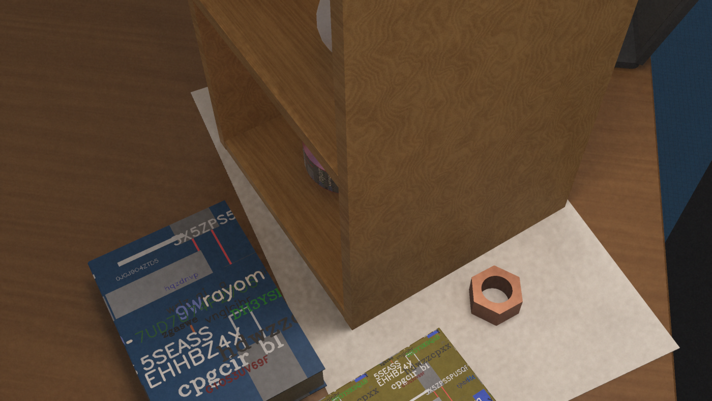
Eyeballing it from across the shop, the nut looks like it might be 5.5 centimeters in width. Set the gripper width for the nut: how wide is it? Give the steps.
Depth ≈ 62.9 cm
Edges: (470, 284), (520, 307)
Span in pixels = √((520 − 470)² + (307 − 284)²) = 55 px
Focal length ≈ 790 px
Real span = depth × span in pixels ÷ focal length = 62.9 × 55 ÷ 790 = 4.4 cm
